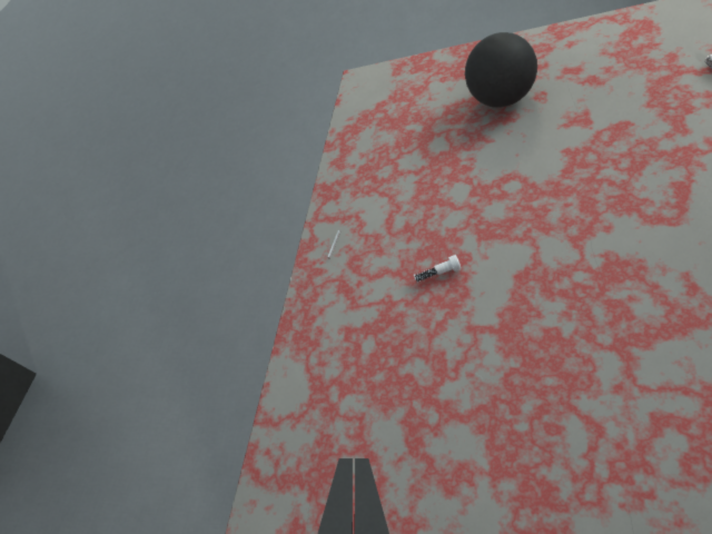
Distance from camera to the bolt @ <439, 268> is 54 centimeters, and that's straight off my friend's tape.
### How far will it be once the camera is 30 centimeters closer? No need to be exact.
That would be 24 centimeters.

